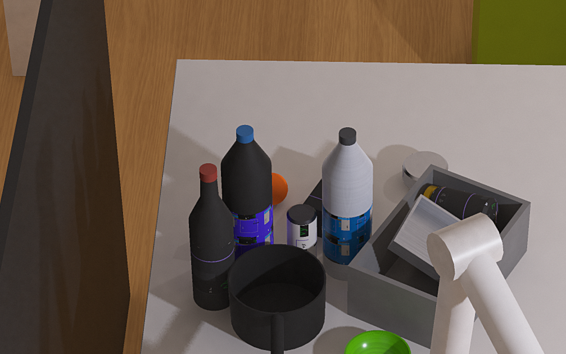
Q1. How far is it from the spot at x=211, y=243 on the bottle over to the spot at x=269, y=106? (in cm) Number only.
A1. 58

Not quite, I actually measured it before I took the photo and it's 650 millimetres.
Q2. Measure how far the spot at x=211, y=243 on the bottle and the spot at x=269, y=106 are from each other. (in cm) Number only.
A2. 65

